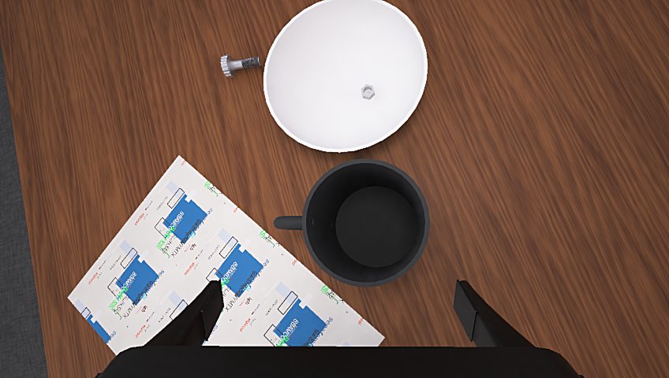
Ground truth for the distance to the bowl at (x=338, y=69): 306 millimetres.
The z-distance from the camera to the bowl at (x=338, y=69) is 306 millimetres.
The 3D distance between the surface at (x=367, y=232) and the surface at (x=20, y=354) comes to 1382 millimetres.
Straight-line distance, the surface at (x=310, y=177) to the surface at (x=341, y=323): 127 millimetres.
